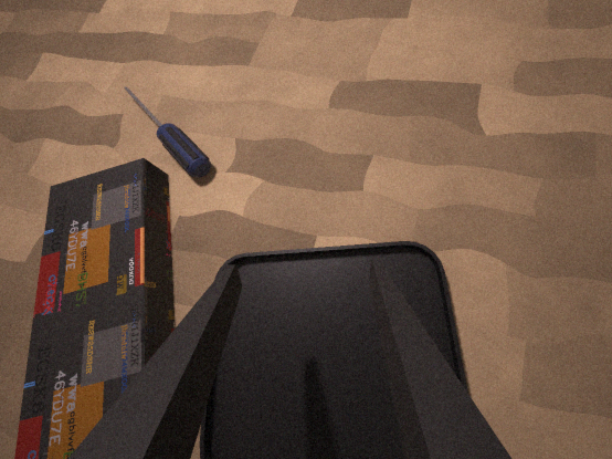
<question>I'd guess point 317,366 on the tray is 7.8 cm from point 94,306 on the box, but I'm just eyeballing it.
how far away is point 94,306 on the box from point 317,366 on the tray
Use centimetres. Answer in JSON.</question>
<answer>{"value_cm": 16}</answer>
